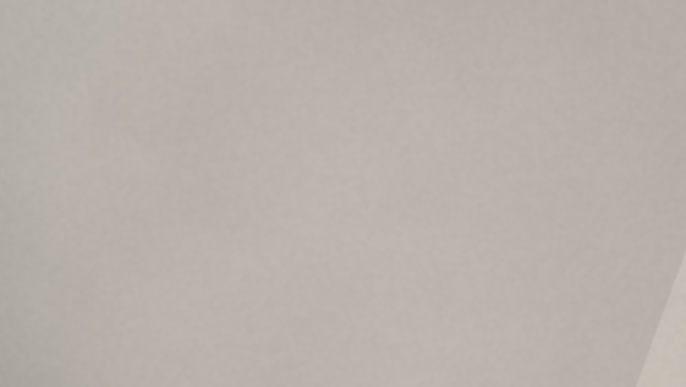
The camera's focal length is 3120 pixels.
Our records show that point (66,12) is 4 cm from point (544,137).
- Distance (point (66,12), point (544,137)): 4 cm
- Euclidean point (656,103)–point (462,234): 2 cm
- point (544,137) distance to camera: 25 cm
